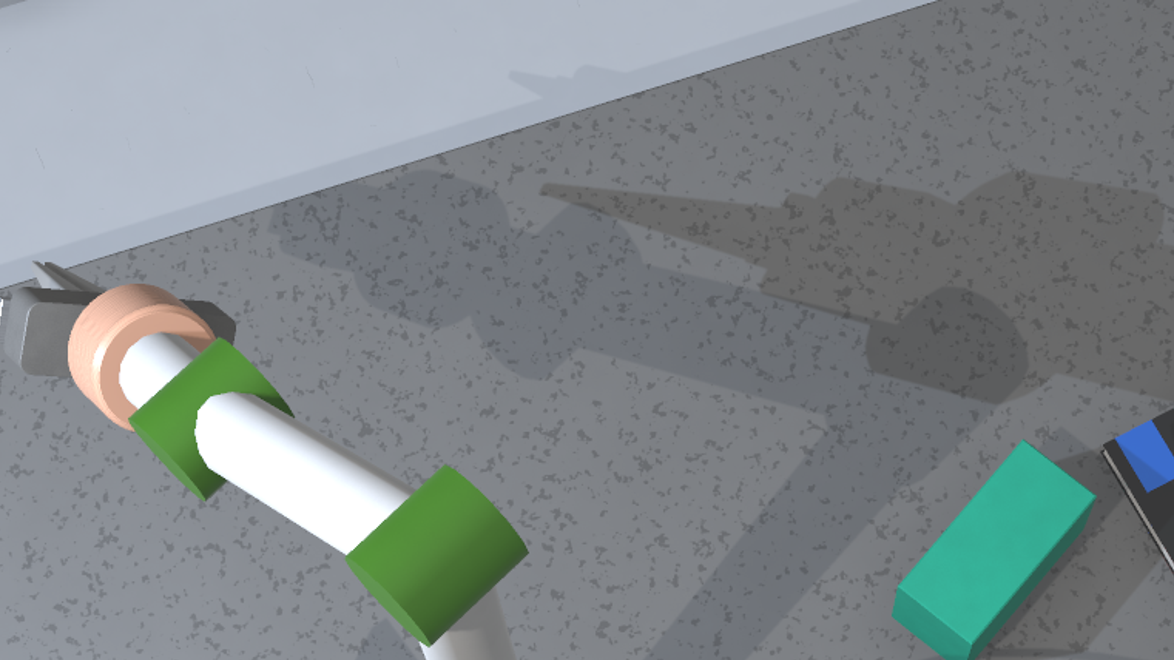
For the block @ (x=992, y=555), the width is 0.06 m.
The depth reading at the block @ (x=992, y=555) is 1.84 m.
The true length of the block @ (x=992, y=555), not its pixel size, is 0.14 m.
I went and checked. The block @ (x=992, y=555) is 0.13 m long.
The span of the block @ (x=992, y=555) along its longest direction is 0.13 m.
